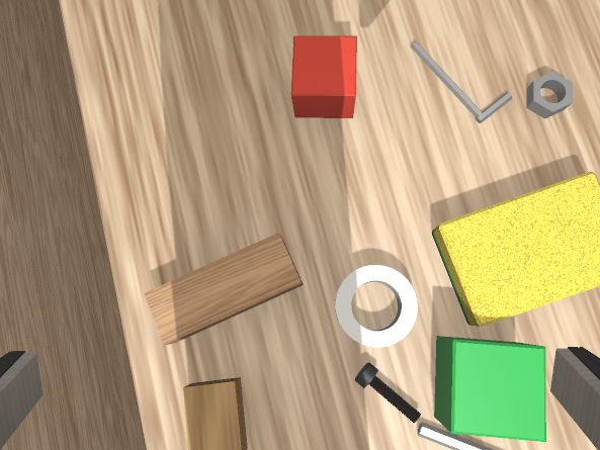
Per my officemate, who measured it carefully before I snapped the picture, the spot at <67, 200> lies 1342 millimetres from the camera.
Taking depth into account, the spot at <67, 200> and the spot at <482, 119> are 1171 millimetres apart.
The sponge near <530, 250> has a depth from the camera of 390 millimetres.
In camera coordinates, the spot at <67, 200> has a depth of 1342 millimetres.
